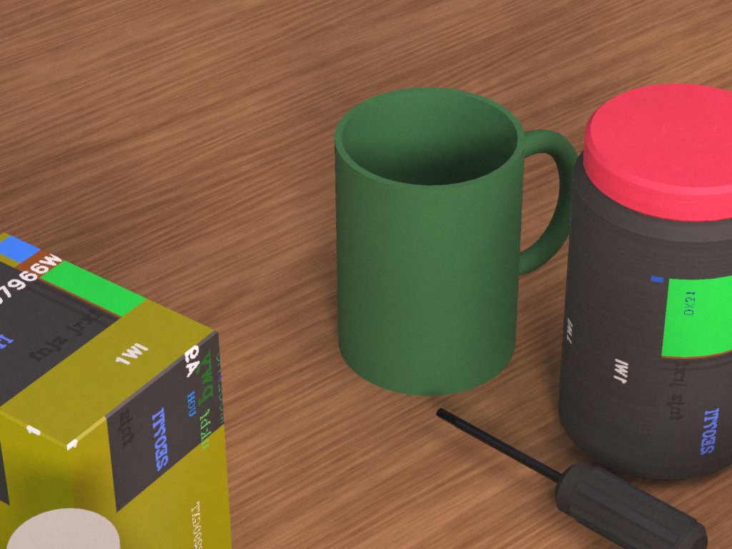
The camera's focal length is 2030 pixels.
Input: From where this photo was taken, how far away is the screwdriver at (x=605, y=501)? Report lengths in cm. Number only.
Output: 76.5
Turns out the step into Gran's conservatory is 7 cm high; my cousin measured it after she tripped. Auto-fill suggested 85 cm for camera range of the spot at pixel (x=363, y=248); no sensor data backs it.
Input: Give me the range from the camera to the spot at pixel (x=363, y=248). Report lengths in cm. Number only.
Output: 81.7
